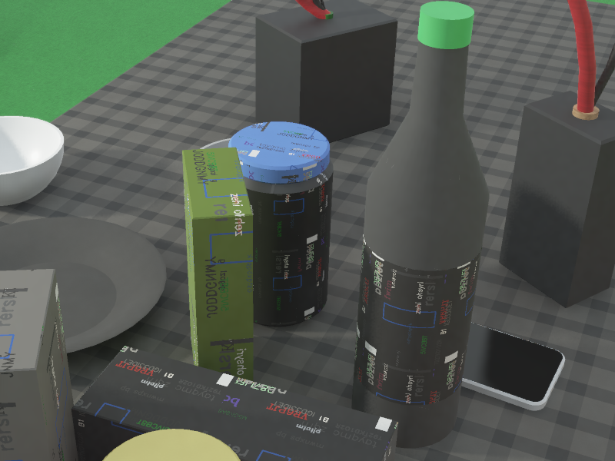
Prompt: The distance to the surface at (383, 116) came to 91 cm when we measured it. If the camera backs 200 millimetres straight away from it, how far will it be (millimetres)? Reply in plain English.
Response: That would be 1110 millimetres.

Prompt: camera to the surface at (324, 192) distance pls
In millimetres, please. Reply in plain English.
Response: That's 616 millimetres.

